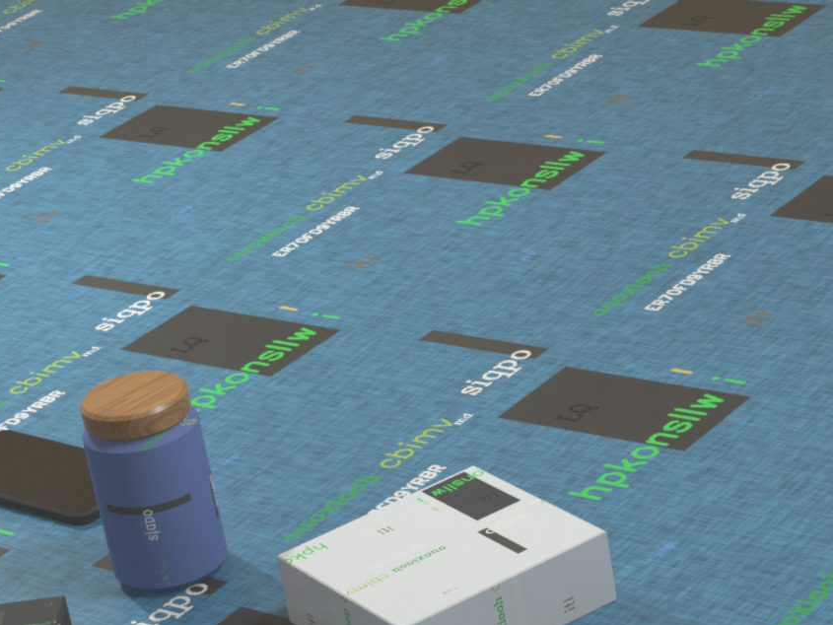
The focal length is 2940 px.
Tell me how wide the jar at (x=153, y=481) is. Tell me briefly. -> 0.2 ft or so.
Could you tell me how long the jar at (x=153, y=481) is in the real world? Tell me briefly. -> 0.4 ft or so.
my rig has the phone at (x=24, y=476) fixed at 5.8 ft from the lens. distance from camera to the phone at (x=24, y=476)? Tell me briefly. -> It's 5.8 ft away.
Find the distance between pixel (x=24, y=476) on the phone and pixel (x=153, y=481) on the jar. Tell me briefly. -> It comes to 0.7 ft.
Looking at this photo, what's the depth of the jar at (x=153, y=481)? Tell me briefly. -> The camera is 5.2 ft from the jar at (x=153, y=481).
